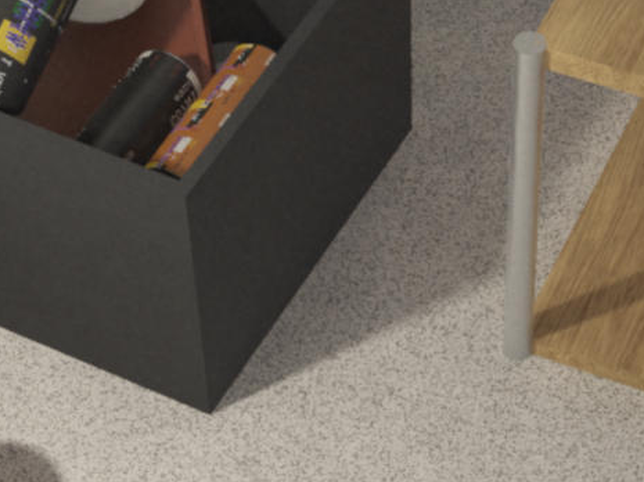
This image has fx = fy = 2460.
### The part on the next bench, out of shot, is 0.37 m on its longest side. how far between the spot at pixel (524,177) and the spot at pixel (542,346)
0.17 m

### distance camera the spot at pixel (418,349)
1.69 m

